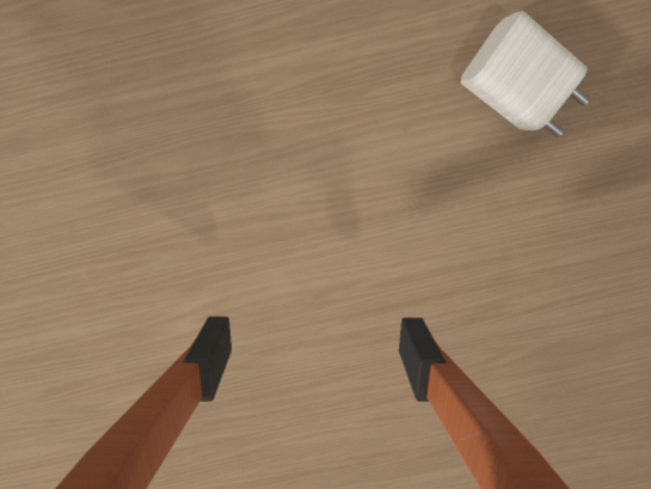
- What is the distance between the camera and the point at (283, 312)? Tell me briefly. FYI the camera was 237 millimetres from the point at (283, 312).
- From what you told me, 237 millimetres.
